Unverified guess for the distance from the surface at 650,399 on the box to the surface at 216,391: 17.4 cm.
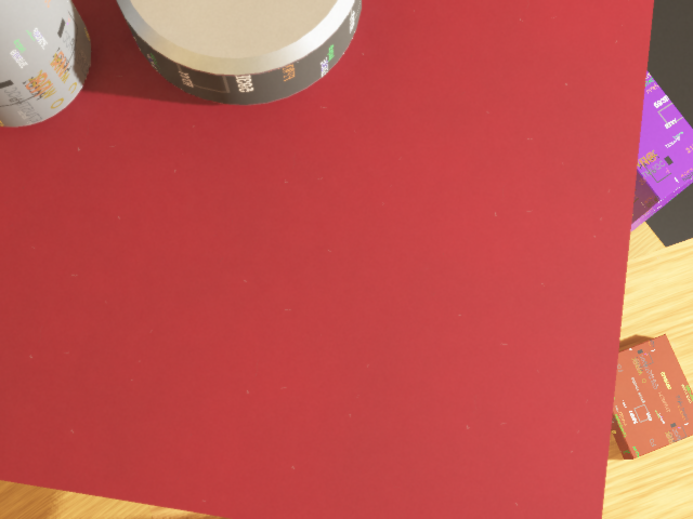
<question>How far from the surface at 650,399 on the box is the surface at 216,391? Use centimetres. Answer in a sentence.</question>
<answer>It's about 58 cm.</answer>
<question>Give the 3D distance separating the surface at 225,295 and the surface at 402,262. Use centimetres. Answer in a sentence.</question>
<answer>That's roughly 6.2 cm.</answer>
